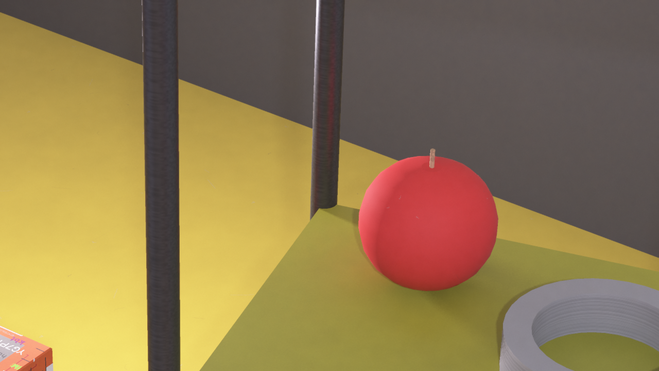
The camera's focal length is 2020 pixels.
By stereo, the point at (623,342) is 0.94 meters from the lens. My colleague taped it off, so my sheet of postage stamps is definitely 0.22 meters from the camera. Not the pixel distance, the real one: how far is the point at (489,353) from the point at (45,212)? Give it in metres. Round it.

0.7 meters

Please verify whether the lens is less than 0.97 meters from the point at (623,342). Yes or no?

yes

